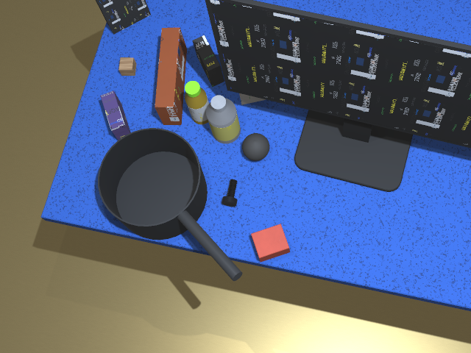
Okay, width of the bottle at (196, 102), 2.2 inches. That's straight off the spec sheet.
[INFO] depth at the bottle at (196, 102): 71.1 inches
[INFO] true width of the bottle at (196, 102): 2.2 inches
